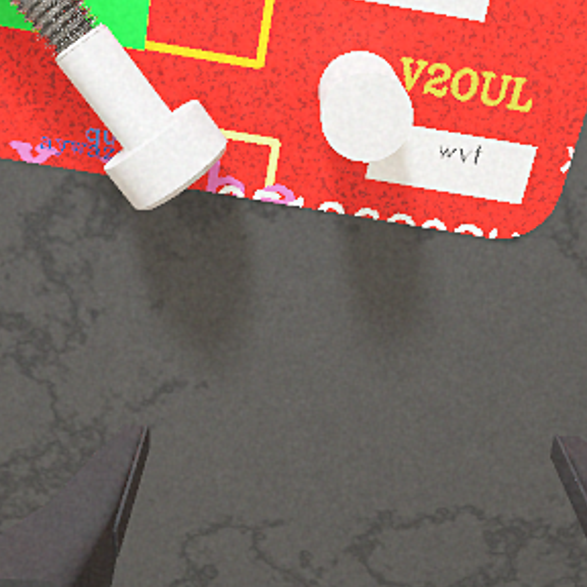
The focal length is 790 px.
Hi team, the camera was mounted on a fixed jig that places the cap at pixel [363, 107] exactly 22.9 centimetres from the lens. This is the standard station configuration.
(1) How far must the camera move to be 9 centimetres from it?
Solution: 13.9 centimetres
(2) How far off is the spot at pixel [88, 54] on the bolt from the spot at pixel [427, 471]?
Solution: 21.5 centimetres
